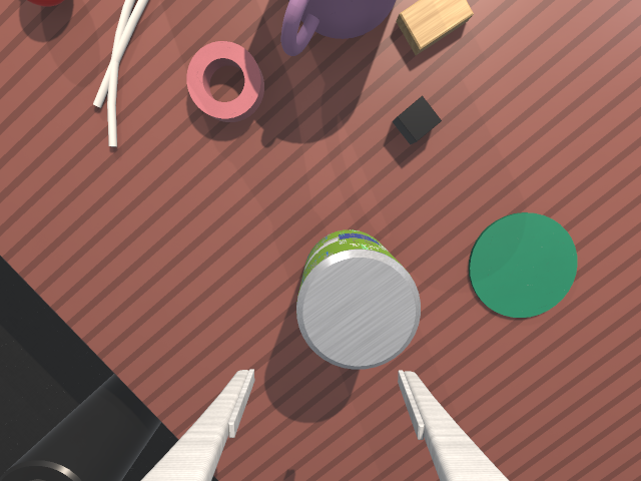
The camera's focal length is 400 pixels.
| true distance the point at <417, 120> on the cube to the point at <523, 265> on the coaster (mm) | 152 |
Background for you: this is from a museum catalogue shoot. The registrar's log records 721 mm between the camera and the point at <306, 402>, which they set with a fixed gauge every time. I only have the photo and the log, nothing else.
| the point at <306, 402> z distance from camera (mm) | 721 |
